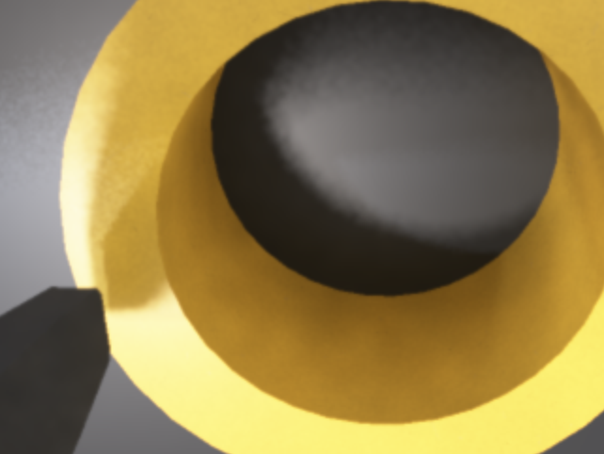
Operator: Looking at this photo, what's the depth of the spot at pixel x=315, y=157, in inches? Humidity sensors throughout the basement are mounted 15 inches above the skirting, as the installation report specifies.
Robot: 7.1 inches
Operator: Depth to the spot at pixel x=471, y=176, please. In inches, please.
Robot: 7.1 inches
